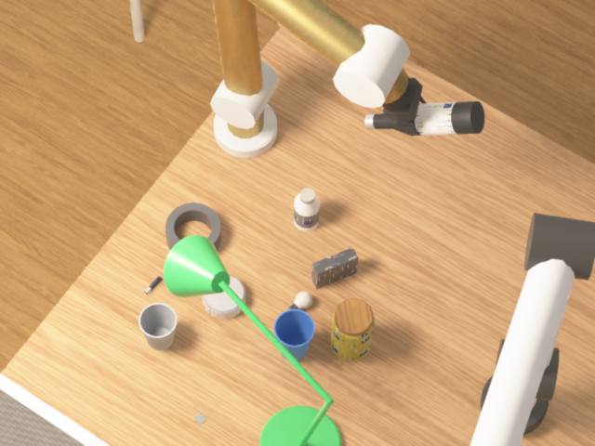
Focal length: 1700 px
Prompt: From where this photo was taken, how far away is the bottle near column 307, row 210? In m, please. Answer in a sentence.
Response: The bottle near column 307, row 210 sits 3.37 meters from the camera.

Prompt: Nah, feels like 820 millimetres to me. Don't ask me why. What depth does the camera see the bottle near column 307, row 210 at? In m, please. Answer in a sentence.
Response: The camera sees the bottle near column 307, row 210 at a depth of 3.37 meters.

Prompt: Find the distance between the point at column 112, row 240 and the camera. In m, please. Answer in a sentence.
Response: The camera is separated from the point at column 112, row 240 by 3.43 meters.

